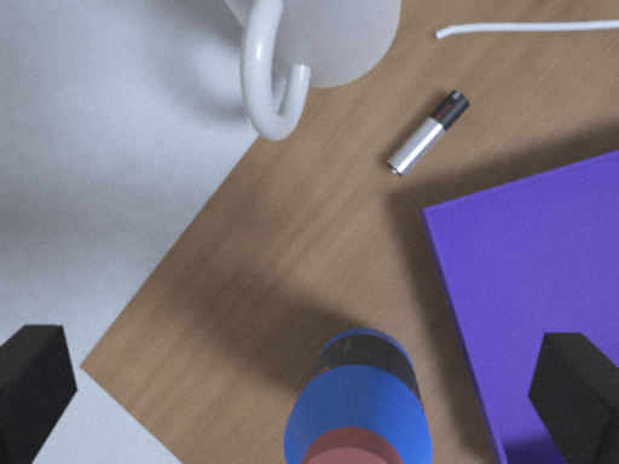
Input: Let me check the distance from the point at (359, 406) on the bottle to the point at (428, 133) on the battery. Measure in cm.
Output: Approximately 12.6 cm.
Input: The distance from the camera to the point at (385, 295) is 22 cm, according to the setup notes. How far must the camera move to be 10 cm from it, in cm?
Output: 12 cm.
